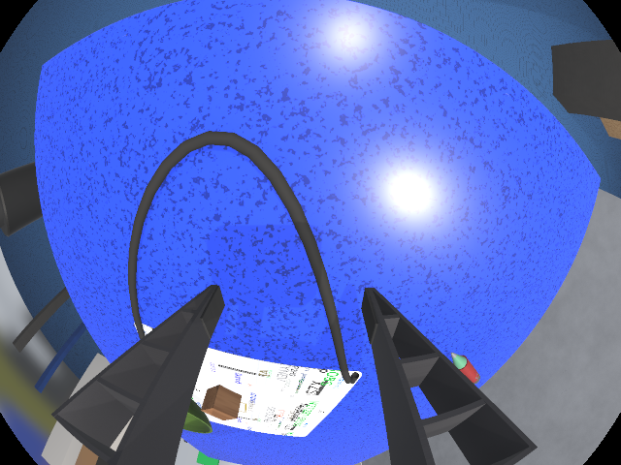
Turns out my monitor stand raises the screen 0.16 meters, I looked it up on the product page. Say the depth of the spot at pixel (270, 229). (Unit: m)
0.113 meters.
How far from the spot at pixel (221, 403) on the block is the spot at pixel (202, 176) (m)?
0.216 meters.
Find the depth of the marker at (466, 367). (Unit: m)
0.158 meters.
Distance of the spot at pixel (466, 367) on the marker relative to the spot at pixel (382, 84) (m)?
0.251 meters.
